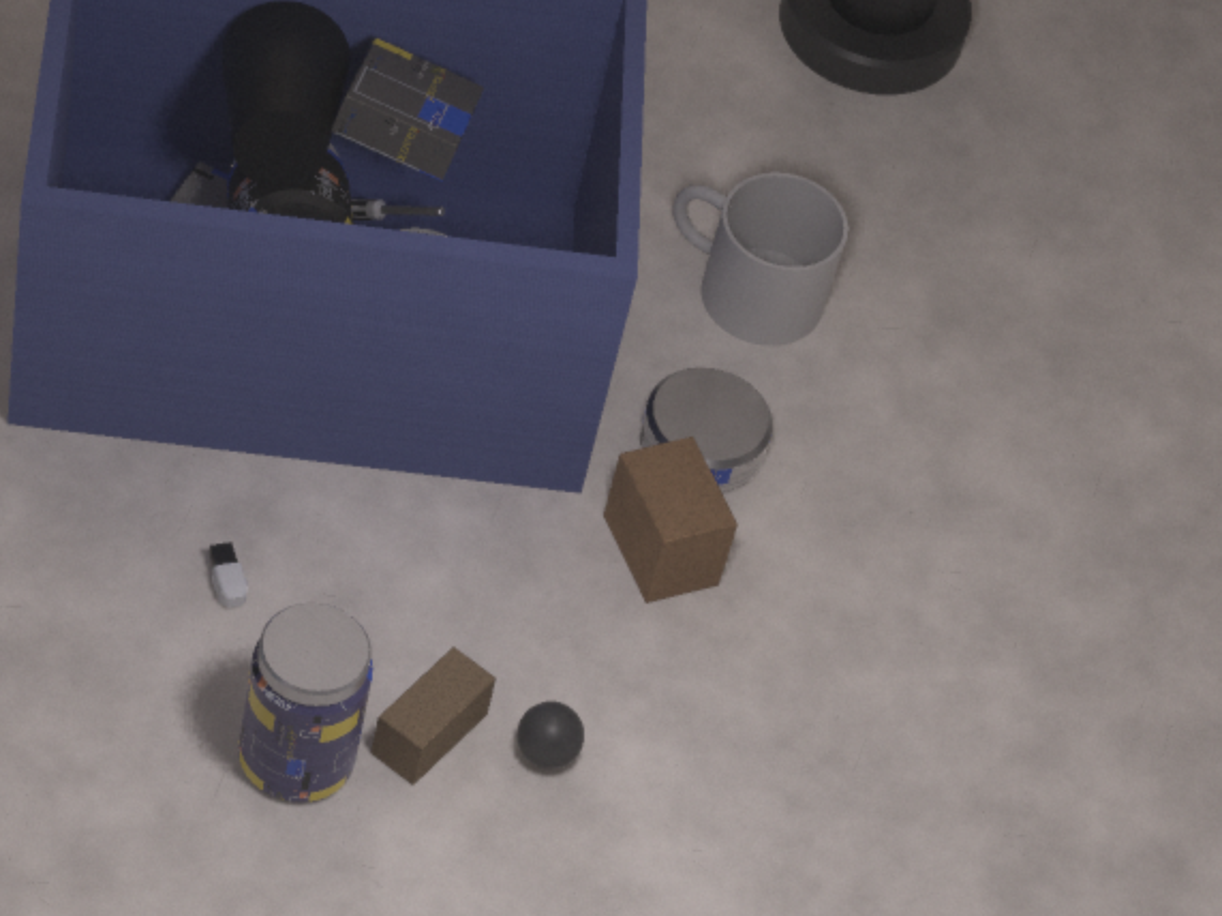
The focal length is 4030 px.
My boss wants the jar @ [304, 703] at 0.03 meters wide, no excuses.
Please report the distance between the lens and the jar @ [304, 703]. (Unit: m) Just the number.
2.41

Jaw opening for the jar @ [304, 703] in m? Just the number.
0.07

